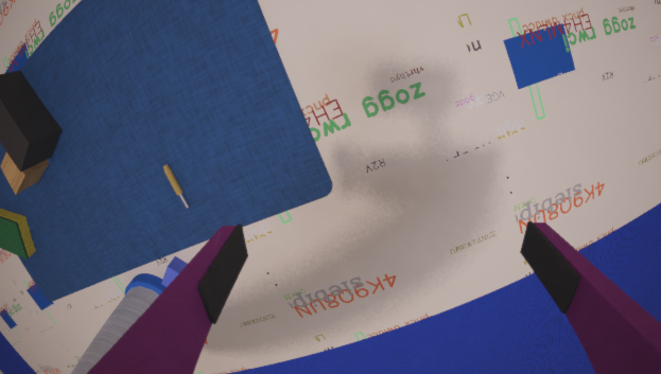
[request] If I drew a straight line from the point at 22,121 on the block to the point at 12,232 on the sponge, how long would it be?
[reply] The distance from the point at 22,121 on the block to the point at 12,232 on the sponge is 23 cm.
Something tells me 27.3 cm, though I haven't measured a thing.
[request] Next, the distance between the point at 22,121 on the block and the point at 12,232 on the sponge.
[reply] The vector from the point at 22,121 on the block to the point at 12,232 on the sponge has a length of 23 cm.
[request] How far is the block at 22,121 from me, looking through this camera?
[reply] The block at 22,121 sits 26.6 cm from the camera.
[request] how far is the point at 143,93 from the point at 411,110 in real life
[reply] Straight-line distance, the point at 411,110 to the point at 143,93: 27.7 cm.
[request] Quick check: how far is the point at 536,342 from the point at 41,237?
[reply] Between the point at 536,342 and the point at 41,237, the distance is 183 cm.
